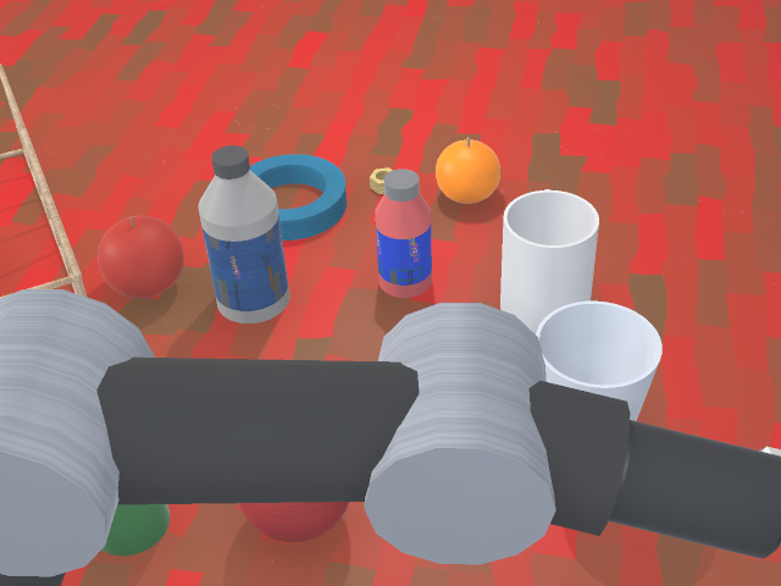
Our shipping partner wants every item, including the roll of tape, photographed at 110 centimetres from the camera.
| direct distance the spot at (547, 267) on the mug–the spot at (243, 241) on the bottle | 25.3 centimetres |
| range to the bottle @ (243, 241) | 89.5 centimetres |
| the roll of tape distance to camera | 110.4 centimetres |
